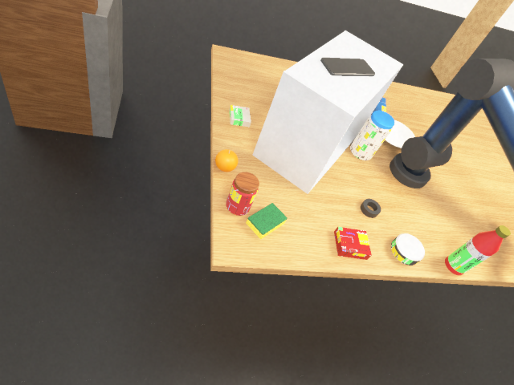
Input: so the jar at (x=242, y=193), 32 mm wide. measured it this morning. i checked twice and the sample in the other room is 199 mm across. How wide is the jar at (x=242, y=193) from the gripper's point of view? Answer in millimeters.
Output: 32 mm.
